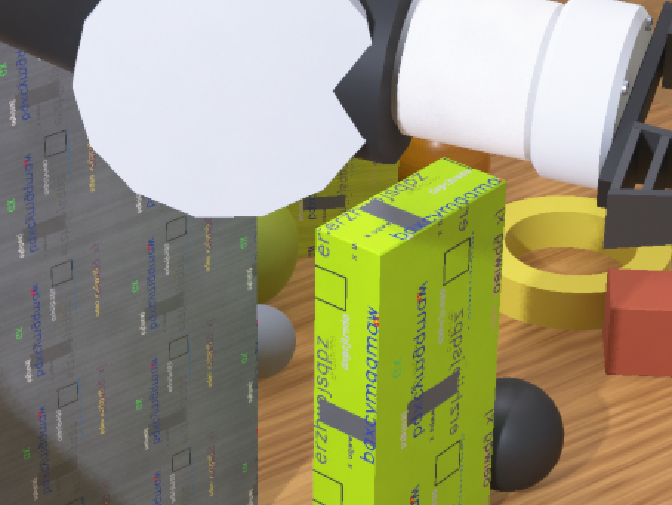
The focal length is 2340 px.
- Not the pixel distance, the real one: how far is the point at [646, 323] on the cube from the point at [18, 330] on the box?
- Around 15.6 inches, point to point.
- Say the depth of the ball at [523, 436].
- The ball at [523, 436] sits about 44.8 inches away.
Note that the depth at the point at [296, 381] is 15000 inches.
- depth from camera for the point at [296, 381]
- 15000 inches can't be right. It looks like about 49.5 inches.
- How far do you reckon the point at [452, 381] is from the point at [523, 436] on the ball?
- About 2.9 inches, straight-line.
